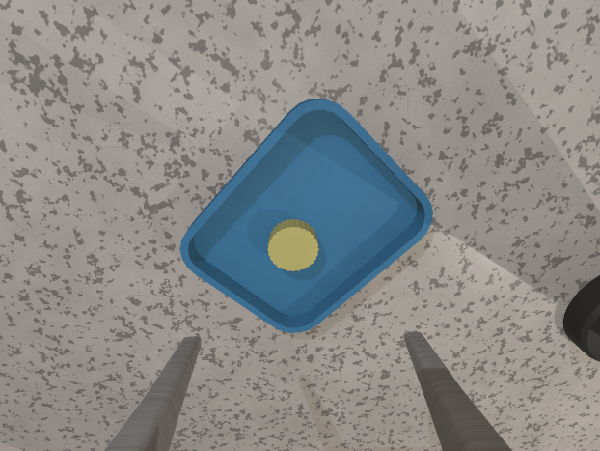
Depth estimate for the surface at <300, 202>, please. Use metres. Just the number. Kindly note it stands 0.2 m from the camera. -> 0.2
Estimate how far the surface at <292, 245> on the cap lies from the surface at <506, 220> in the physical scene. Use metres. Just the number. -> 0.152
